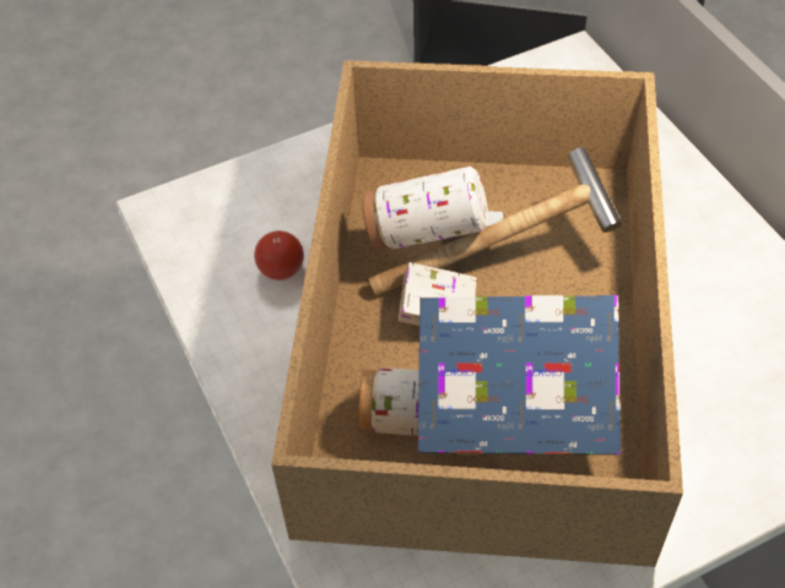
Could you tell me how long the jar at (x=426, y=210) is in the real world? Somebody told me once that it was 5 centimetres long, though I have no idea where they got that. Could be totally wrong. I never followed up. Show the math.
Distance from the camera ≈ 137.4 cm
Opposite edges: (366, 223), (484, 196)
Span in pixels = √((484 − 366)² + (223 − 196)²) = 121 px
Focal length ≈ 1120 px
True span = distance from the camera × span in pixels / focal length = 137.4 × 121 / 1120 = 14.8 cm
